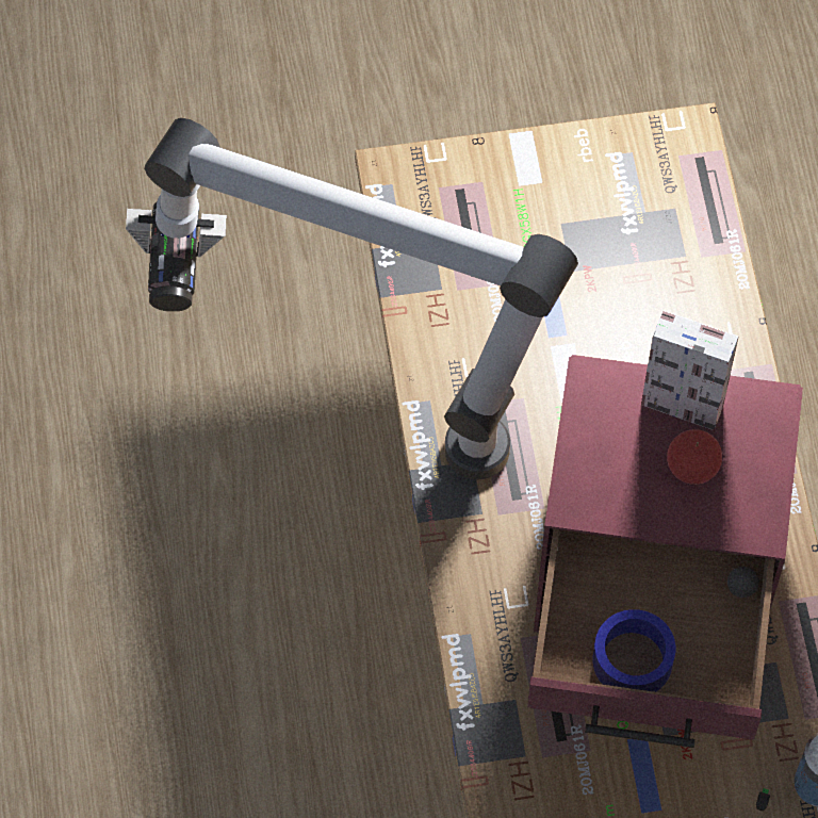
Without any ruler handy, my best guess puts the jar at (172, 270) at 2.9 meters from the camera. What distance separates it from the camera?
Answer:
The camera is 4 meters from the jar at (172, 270).
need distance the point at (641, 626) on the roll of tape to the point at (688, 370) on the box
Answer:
It's about 0.3 meters.
